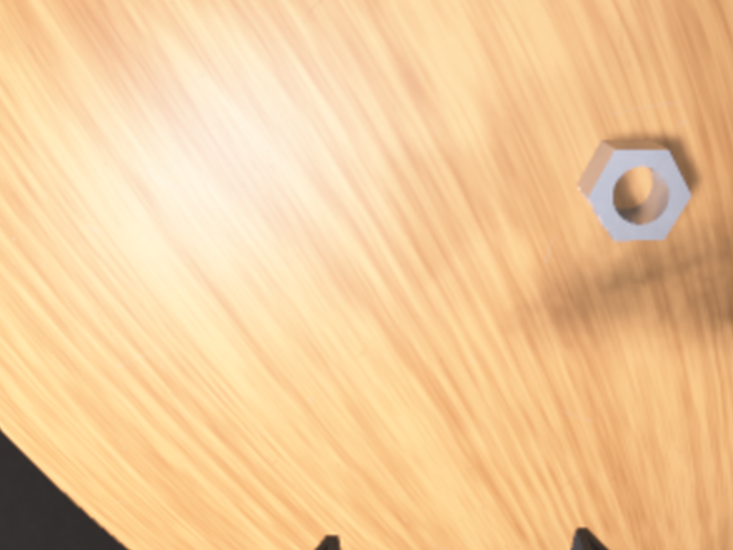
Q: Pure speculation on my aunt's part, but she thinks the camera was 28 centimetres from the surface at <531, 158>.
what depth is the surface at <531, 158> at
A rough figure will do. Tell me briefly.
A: Approximately 21 centimetres.
